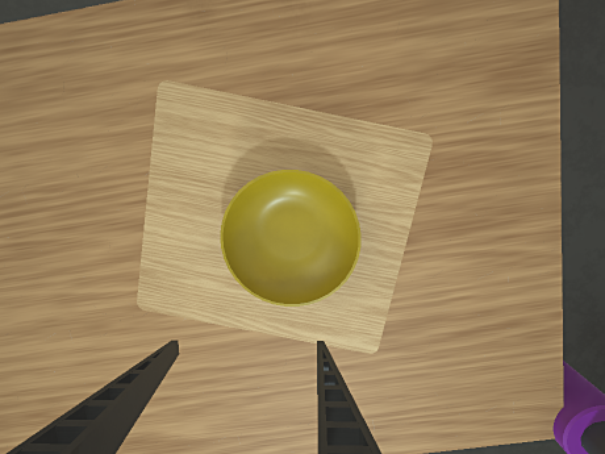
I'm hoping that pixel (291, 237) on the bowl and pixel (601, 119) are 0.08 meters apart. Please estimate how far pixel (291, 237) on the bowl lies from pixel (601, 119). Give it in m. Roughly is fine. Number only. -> 1.38
